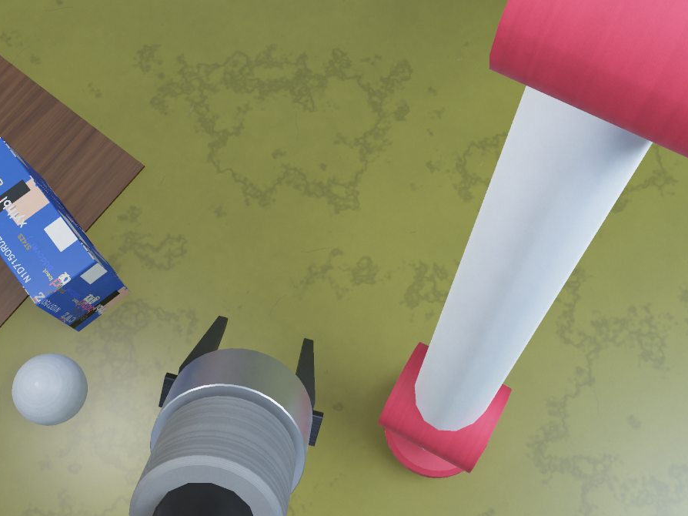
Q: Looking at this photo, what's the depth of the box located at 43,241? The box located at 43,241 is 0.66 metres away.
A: 0.66 metres.
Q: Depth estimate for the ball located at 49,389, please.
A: 0.67 metres.
